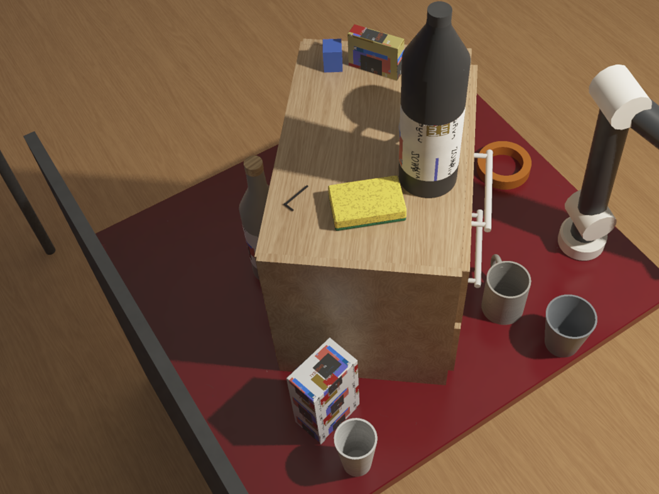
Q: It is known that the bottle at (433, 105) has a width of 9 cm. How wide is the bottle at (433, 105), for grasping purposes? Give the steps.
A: Real size: about 9.0 cm (as stated)
No estimate is needed, so the answer is 9.0 cm.
